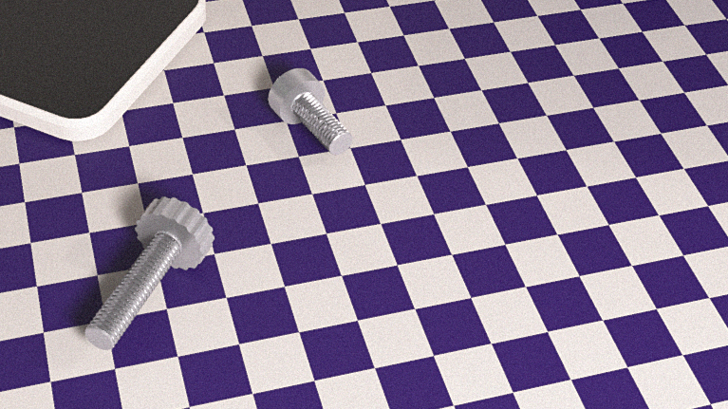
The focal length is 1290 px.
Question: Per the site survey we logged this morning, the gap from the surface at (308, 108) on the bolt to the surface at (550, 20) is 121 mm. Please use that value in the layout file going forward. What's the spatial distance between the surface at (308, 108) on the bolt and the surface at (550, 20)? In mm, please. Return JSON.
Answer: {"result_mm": 121}

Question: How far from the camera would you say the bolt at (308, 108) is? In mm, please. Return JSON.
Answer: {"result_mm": 452}

